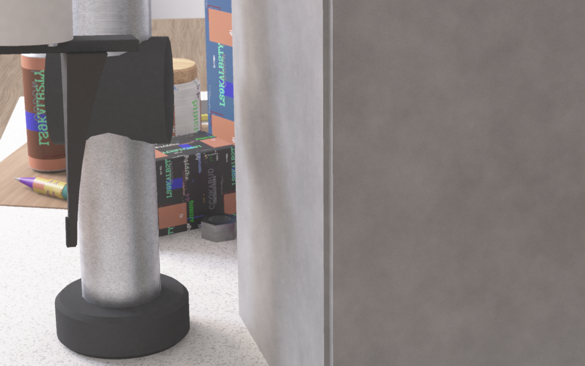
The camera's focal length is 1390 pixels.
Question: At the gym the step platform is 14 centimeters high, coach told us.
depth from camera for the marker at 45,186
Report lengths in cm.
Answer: The marker at 45,186 sits 143.3 centimeters from the camera.

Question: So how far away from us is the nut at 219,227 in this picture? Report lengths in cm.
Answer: The depth of the nut at 219,227 is 130.5 centimeters.

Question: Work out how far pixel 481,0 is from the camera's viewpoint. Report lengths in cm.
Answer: Measured from the camera, pixel 481,0 is 84 centimeters away.

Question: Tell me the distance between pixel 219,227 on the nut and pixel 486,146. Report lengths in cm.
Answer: The direct distance between pixel 219,227 on the nut and pixel 486,146 works out to 47.9 centimeters.

